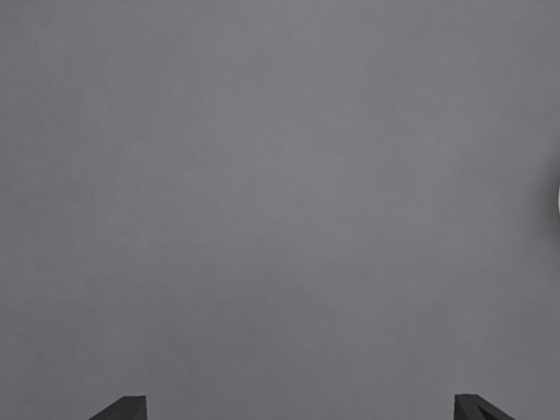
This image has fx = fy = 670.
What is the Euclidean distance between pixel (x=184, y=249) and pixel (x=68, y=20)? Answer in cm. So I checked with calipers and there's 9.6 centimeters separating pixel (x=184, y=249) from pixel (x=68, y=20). The answer is 9.6 centimeters.
